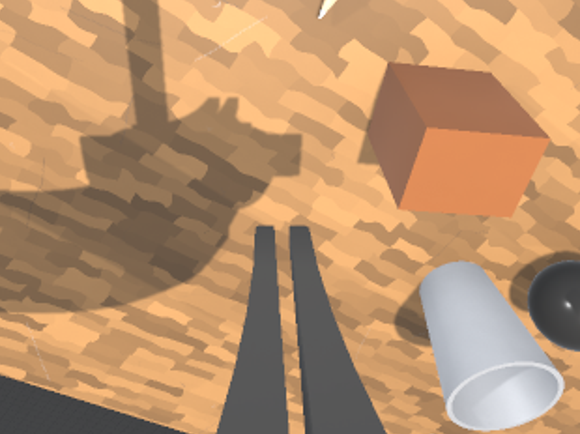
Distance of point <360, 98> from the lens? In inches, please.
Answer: Roughly 11.8 in from the viewpoint.
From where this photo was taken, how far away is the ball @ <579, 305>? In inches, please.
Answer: 14.1 in or so.
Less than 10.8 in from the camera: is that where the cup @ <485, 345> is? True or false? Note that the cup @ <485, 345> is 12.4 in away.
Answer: false
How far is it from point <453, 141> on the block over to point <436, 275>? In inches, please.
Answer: I get 6 in.
